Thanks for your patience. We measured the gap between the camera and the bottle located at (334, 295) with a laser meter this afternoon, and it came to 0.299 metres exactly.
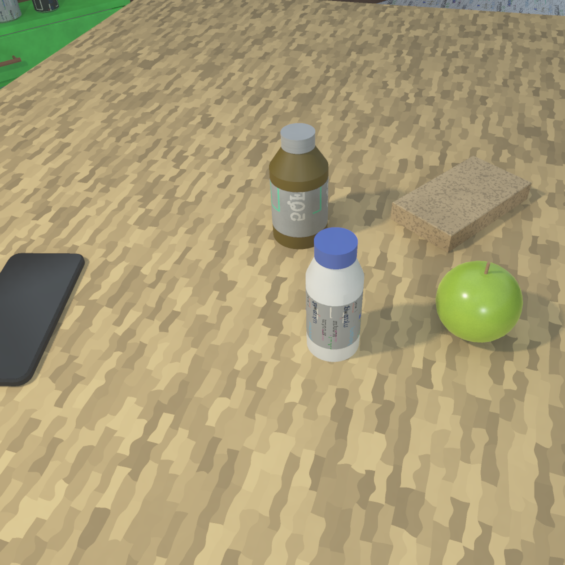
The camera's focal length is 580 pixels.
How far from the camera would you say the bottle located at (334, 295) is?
0.299 metres.
